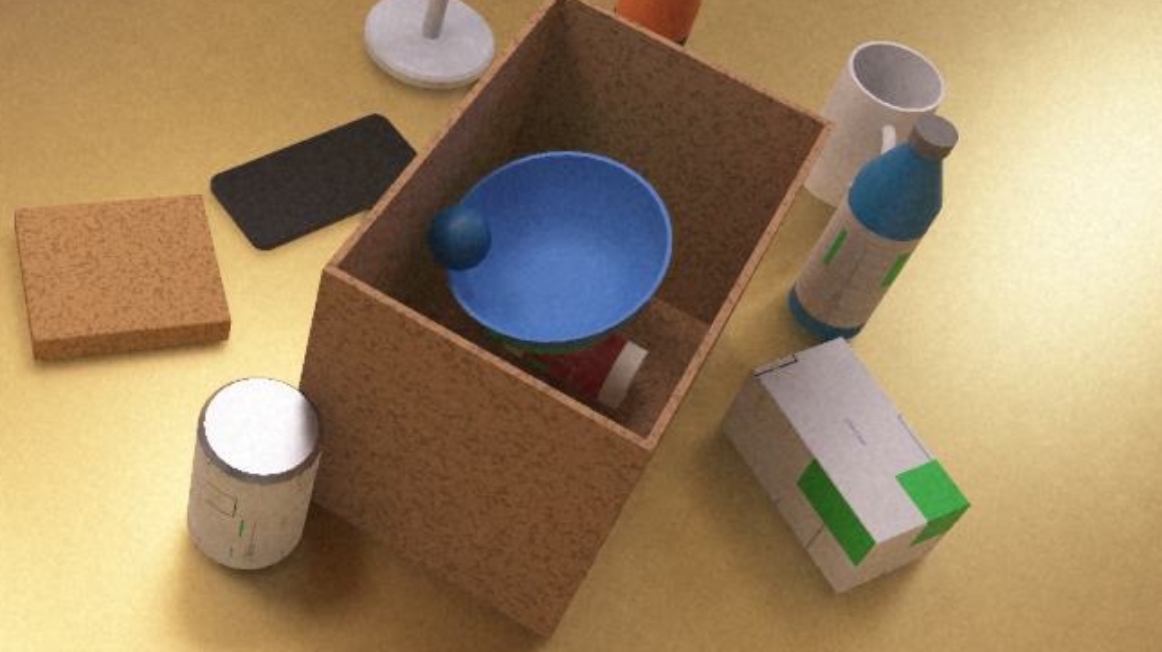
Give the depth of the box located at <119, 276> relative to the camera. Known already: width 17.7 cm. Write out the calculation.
Physical span ≈ 17.7 cm (given)
Endpoints: (24, 285), (216, 264)
Apparent span = √((216 - 24)² + (285 - 264)²) = 193 px
Focal length ≈ 1560 px
Depth = focal length · physical span / apparent span = 1560 · 17.7 / 193 = 143.1 cm
